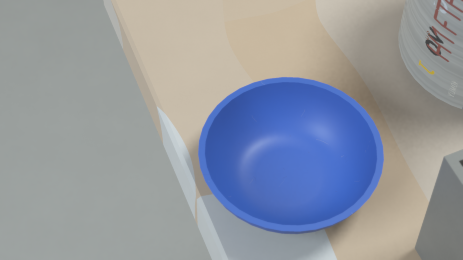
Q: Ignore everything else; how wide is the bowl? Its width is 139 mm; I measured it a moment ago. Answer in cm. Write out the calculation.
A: Physical span ≈ 13.9 cm (from the question)
No estimate is needed, so the answer is 13.9 cm.
